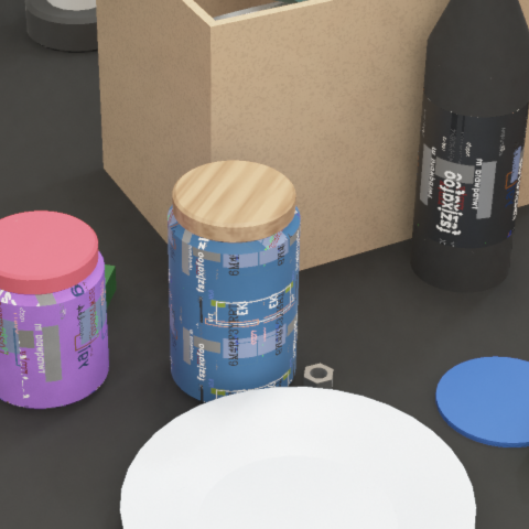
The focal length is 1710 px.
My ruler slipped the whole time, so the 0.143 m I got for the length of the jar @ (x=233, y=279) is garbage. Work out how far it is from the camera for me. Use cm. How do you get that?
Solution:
Physical size ≈ 15.4 cm
Endpoints: (234, 161), (234, 393)
Size in the image = 393 - 161 = 232 px
Depth = focal length * physical size / size in the image = 1710 * 15.4 / 232 = 113.5 cm
